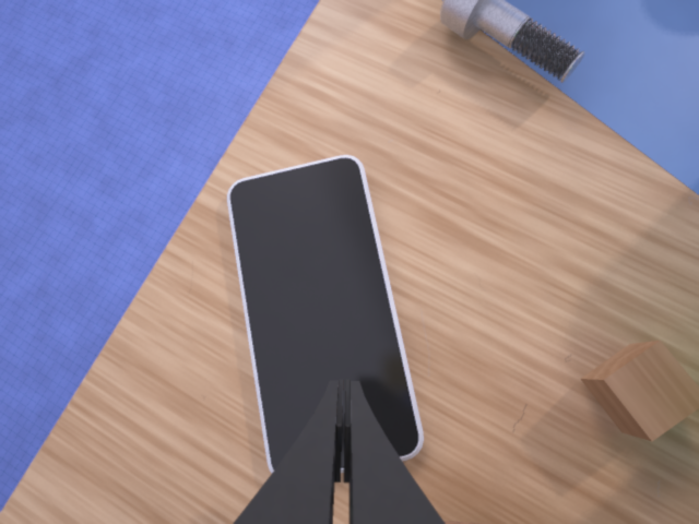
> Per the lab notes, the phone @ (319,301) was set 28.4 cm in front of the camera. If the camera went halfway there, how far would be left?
That comes to 14.2 cm.
